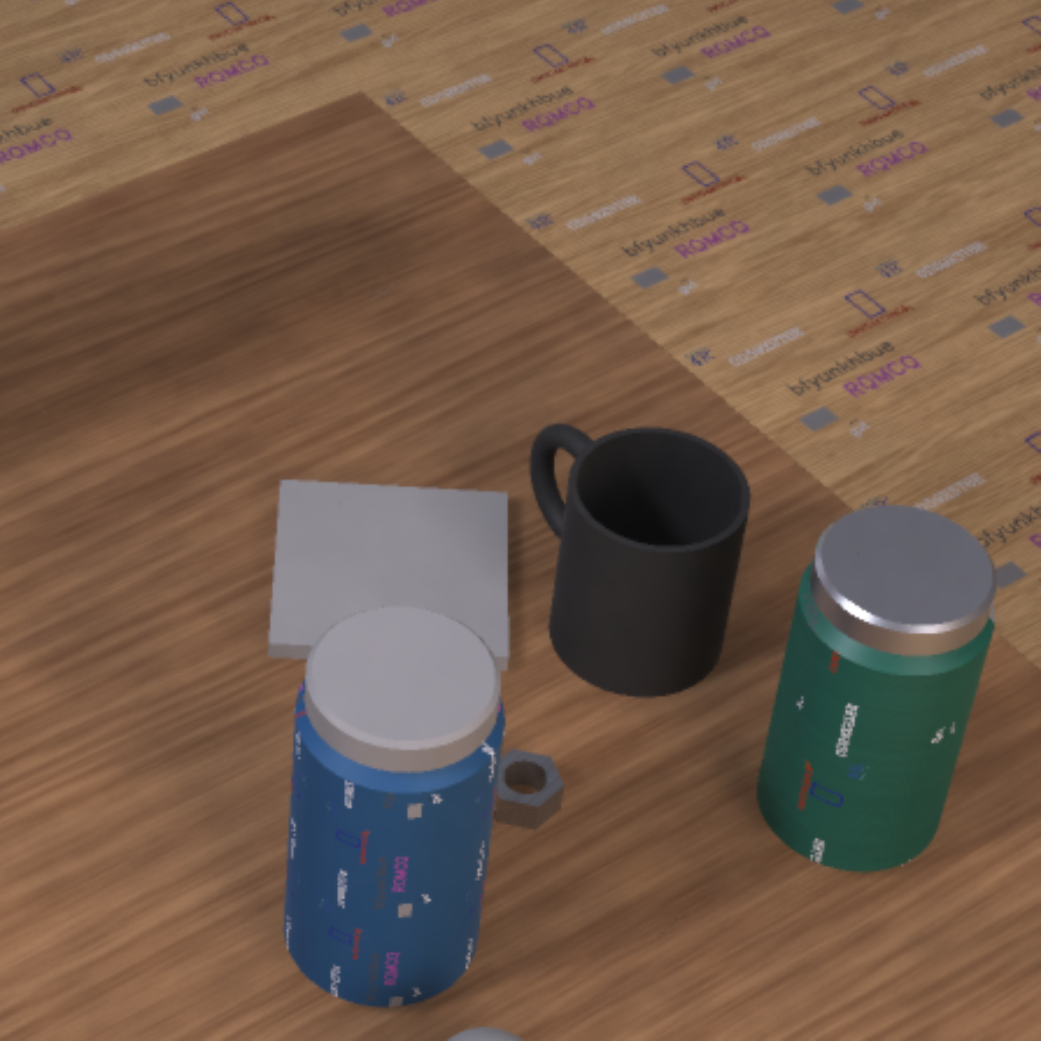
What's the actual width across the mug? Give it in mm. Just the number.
69

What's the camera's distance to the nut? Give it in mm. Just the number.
1132

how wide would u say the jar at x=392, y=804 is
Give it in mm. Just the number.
68

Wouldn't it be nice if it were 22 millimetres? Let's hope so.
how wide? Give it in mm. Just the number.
68

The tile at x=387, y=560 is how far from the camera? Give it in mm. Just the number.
1210

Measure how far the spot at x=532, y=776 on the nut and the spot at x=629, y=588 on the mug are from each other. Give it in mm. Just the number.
80

